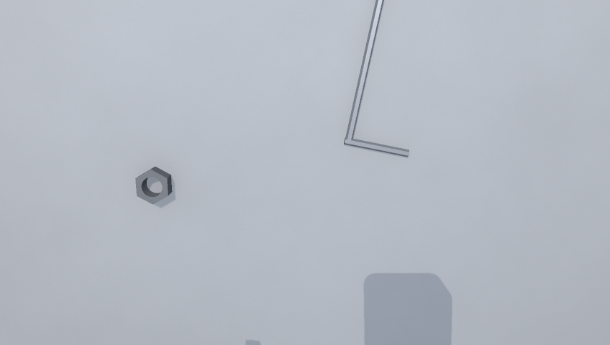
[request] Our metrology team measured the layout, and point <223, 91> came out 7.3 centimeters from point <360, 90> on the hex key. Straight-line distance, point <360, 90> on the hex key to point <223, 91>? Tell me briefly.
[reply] I get 7.3 centimeters.
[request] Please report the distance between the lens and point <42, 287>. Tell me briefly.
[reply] 28 centimeters.
